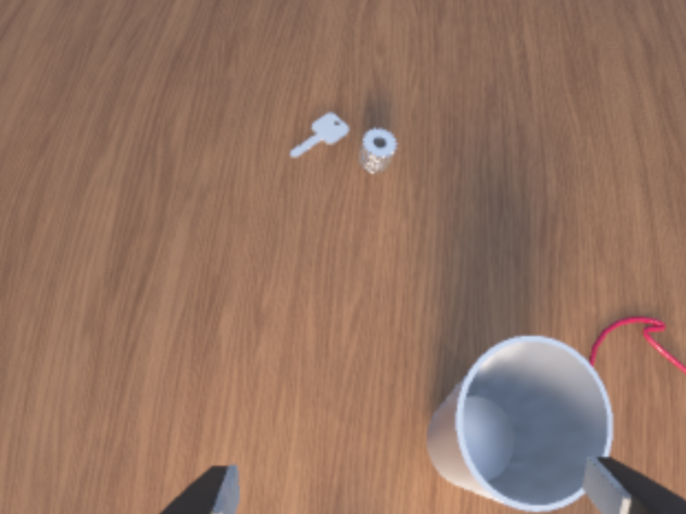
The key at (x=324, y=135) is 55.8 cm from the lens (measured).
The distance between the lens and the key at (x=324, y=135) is 55.8 cm.
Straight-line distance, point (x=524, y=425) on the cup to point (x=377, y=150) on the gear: 27.2 cm.
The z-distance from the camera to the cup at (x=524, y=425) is 45.9 cm.
